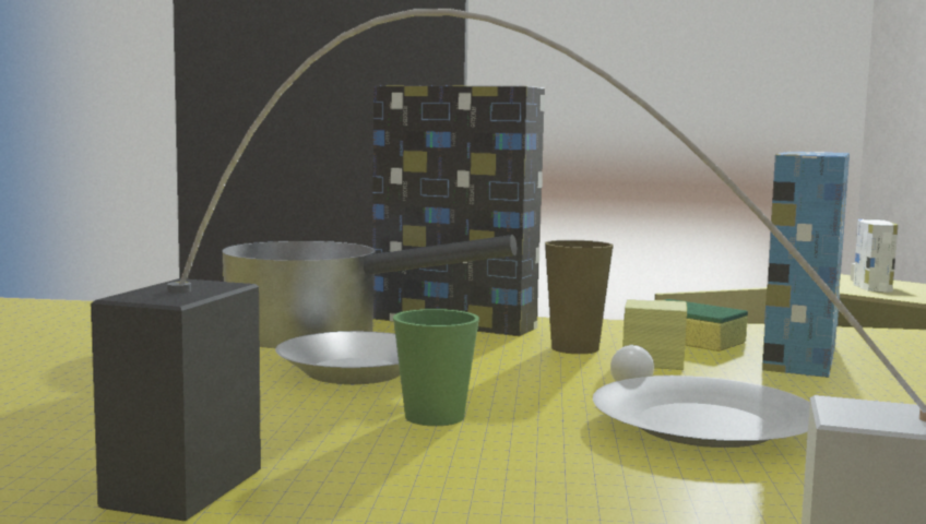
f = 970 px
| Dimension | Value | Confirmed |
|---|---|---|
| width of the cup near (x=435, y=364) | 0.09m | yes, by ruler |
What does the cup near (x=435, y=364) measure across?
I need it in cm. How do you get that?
Real size ≈ 9.0 cm, as given
No estimate is needed, so the answer is 9.0 cm.
